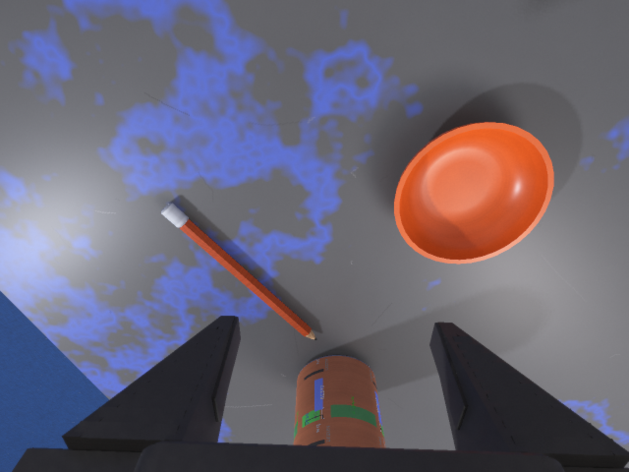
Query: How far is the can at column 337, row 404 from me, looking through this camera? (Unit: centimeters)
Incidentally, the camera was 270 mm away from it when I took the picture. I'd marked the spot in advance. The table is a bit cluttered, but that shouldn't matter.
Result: 27 cm.
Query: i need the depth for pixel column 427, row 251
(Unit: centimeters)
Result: 23.4 cm.
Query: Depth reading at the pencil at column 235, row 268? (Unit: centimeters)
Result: 25.8 cm.
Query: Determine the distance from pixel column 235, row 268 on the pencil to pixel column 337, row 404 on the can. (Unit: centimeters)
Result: 12 cm.
